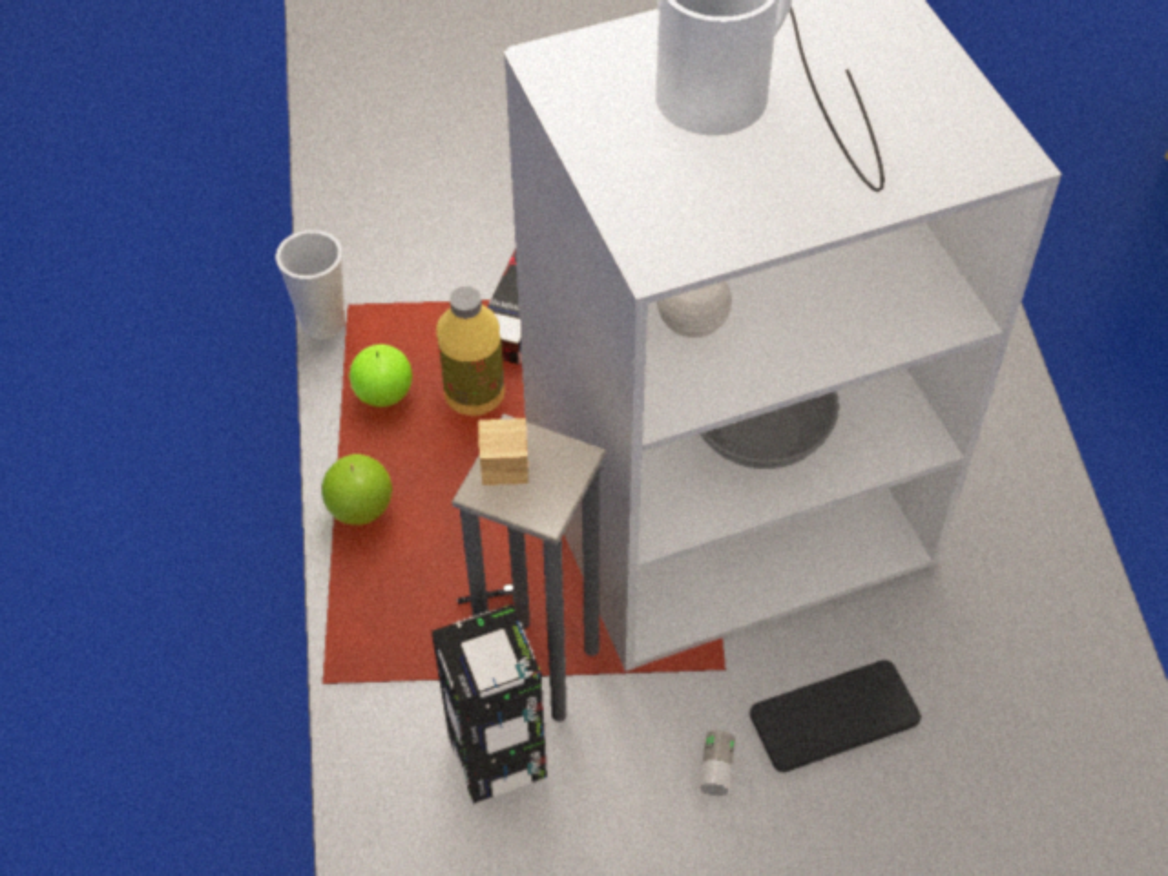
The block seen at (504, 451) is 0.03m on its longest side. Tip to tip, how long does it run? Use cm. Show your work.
True size = 3.0 cm (as stated)
No estimate is needed, so the answer is 3.0 cm.
